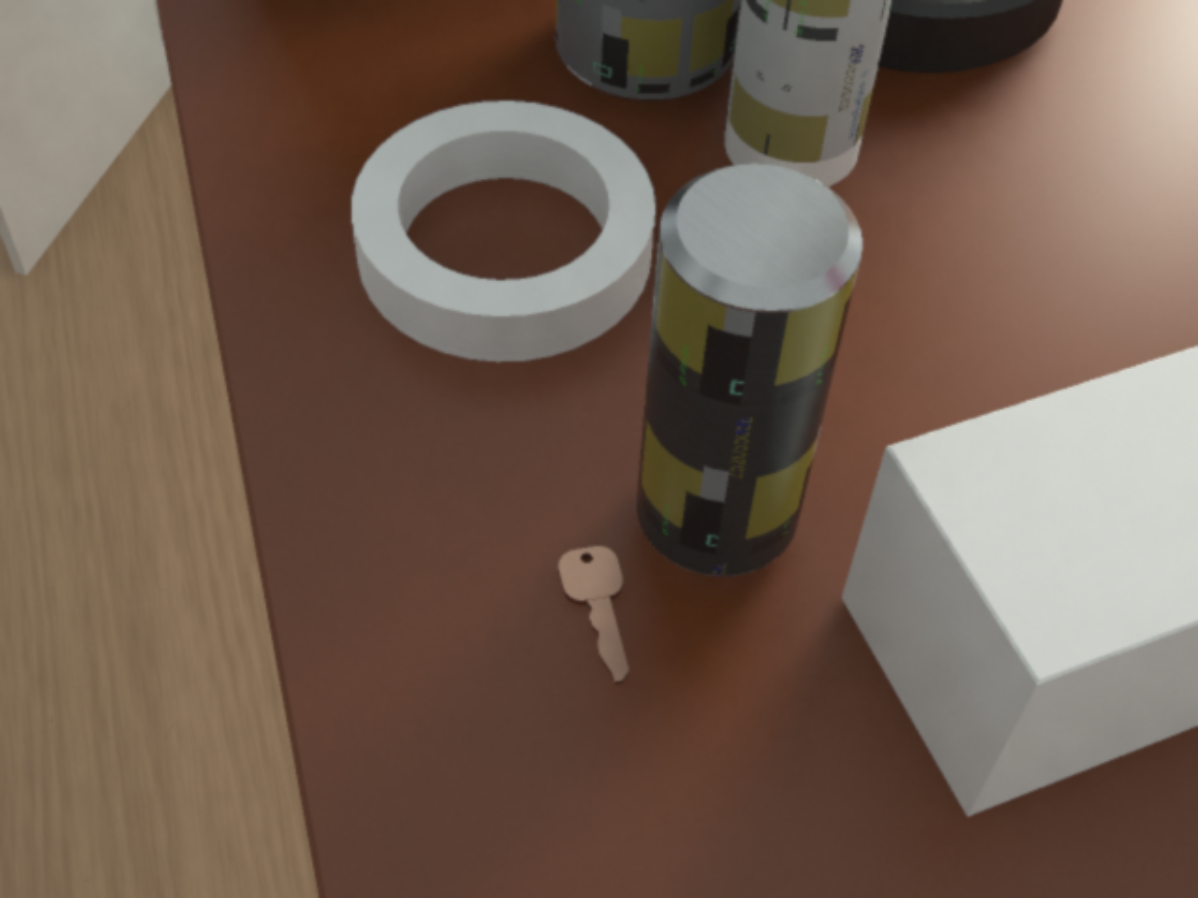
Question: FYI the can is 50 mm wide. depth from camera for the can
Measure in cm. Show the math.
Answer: True size ≈ 5.0 cm, as given
Edge pixels: (650, 349), (828, 391)
Size in the image = √((828 − 650)² + (391 − 349)²) = 183 px
Focal length ≈ 1580 px
Distance = focal length × true size / size in the image = 1580 × 5.0 / 183 = 43.2 cm
